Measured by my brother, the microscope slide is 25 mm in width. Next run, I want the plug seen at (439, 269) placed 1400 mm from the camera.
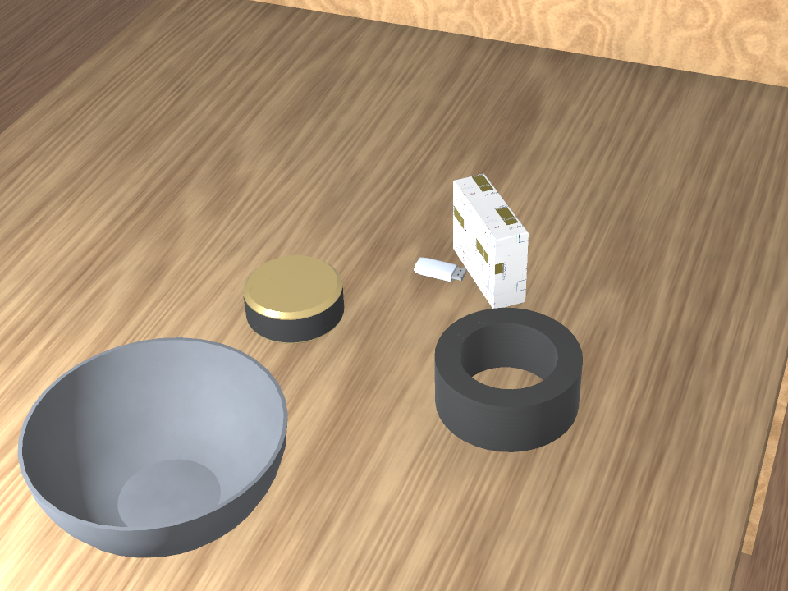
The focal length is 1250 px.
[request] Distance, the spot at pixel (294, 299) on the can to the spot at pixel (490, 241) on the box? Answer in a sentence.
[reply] Taking depth into account, the spot at pixel (294, 299) on the can and the spot at pixel (490, 241) on the box are 171 mm apart.
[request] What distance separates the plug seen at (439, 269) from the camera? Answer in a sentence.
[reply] Along the camera's viewing axis, the plug seen at (439, 269) is 1117 mm out.
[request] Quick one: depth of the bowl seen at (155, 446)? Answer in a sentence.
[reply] Relative to the camera, the bowl seen at (155, 446) sits at a depth of 962 mm.
